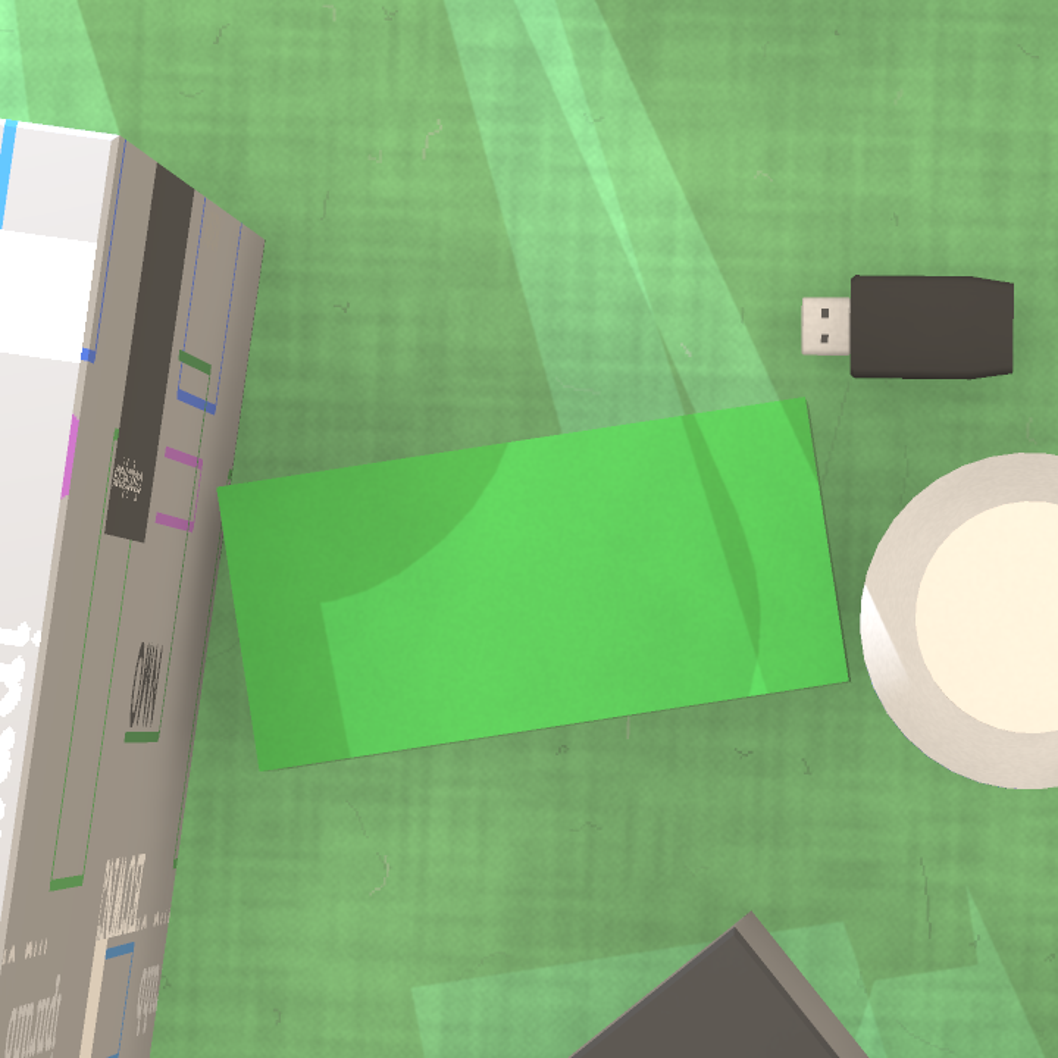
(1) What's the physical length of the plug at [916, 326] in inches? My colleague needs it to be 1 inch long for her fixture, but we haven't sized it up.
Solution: about 1.2 inches
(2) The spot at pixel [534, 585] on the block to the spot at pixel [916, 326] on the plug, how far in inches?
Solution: about 2.7 inches
